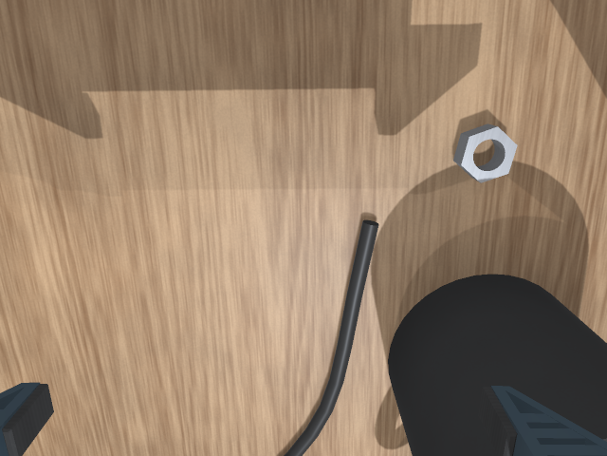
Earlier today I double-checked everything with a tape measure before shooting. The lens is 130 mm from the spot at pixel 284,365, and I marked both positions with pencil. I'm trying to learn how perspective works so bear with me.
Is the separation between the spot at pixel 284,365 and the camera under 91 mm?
no
